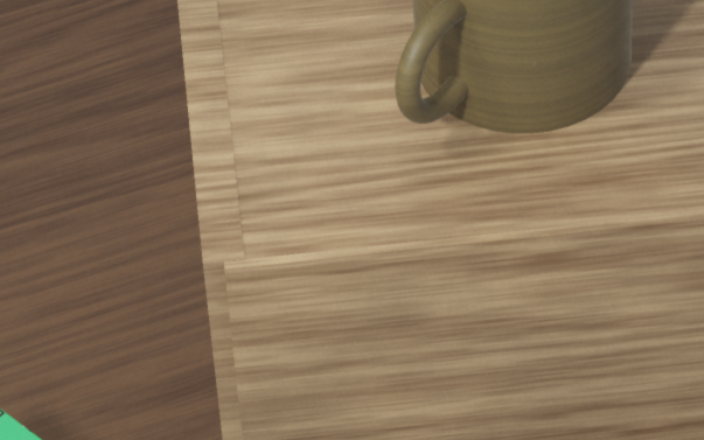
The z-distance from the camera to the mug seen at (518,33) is 1.32 m.
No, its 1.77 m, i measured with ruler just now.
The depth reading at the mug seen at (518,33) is 1.77 m.
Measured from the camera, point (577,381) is 1.86 m away.
